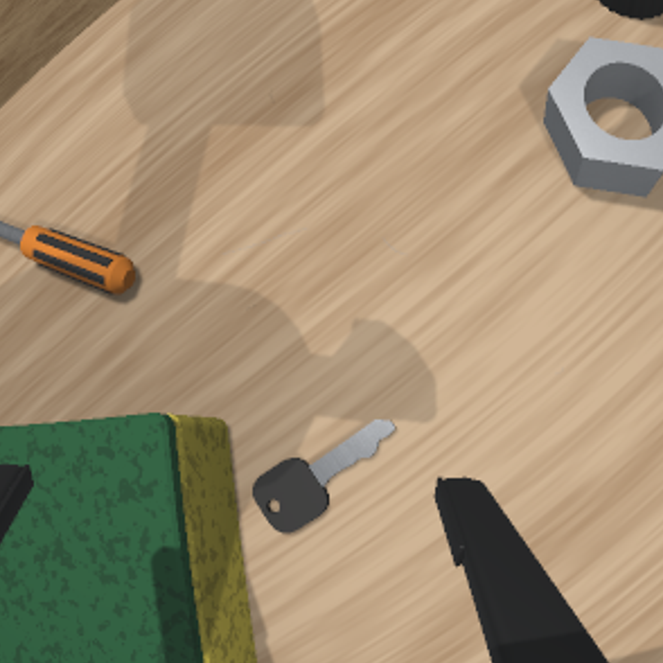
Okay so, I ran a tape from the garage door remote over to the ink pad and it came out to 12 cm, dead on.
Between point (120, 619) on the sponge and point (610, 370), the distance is 14 cm.
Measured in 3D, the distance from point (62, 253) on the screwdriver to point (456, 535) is 16 cm.
